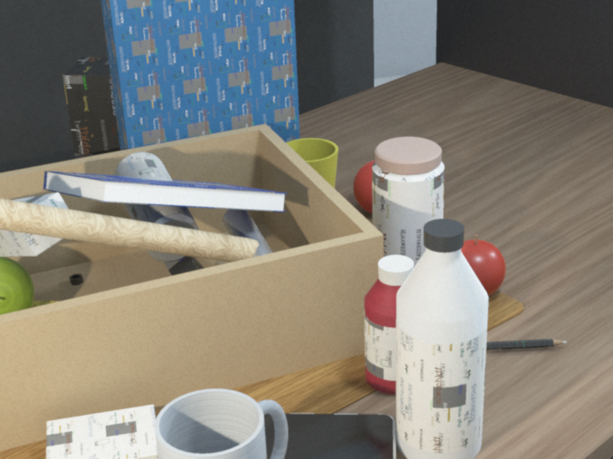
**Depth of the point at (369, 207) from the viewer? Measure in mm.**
1211 millimeters

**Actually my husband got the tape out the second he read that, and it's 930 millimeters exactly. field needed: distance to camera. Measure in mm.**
930 millimeters

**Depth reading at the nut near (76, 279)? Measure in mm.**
845 millimeters

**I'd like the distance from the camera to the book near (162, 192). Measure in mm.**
710 millimeters

